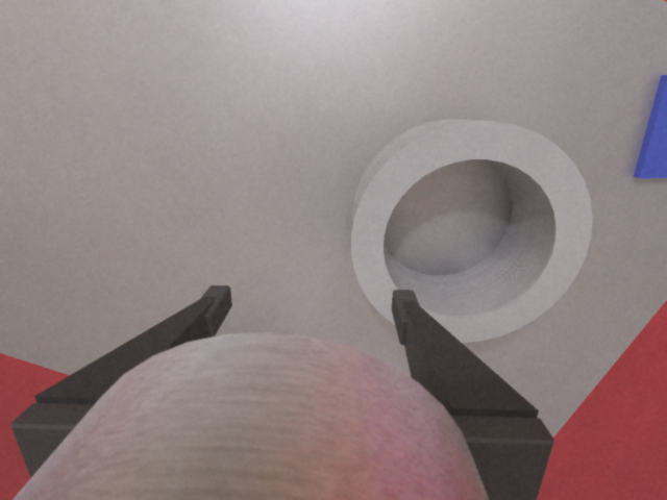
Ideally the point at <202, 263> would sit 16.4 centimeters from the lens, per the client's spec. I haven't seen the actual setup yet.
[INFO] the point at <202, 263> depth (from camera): 22.8 centimeters
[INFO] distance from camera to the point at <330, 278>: 22.7 centimeters
